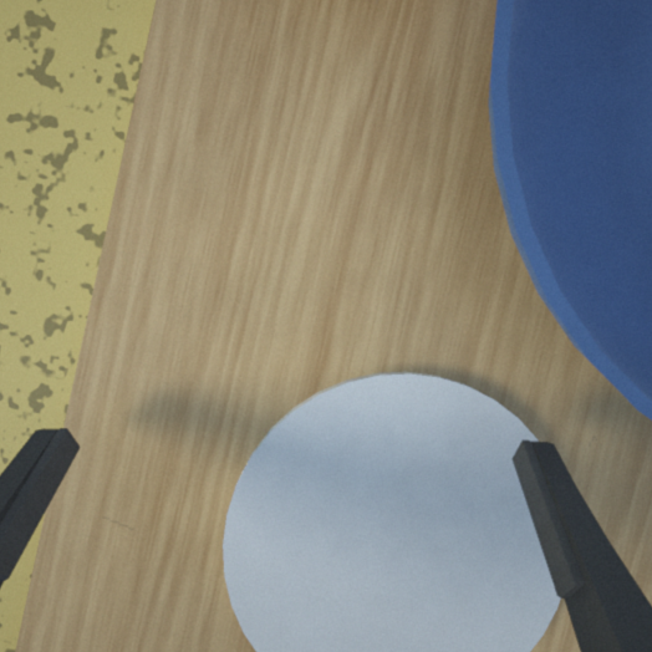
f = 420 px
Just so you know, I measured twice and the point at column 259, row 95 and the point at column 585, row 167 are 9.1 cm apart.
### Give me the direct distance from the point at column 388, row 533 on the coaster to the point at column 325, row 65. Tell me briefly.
I get 13 cm.

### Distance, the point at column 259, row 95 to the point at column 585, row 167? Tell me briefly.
The answer is 9.1 cm.

